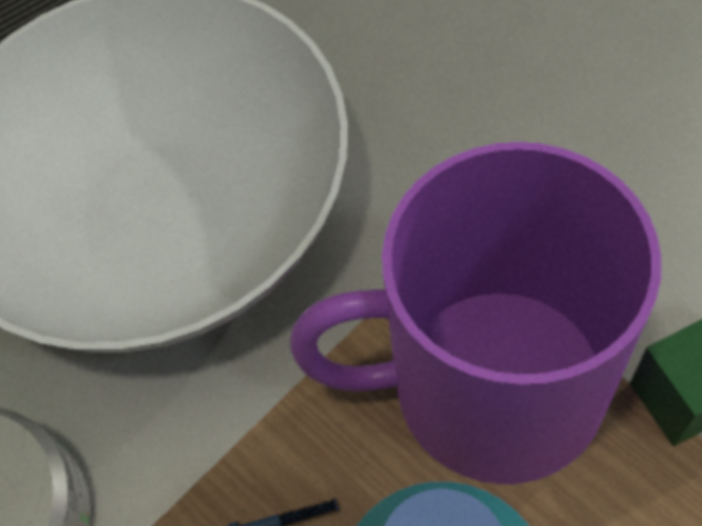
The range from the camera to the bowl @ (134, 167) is 46.8 cm.
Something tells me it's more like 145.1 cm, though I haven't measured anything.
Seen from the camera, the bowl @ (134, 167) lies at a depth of 46.8 cm.
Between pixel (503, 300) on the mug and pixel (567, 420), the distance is 10.1 cm.
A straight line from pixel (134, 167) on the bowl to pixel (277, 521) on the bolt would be 19.1 cm long.
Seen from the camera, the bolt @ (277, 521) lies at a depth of 37.6 cm.
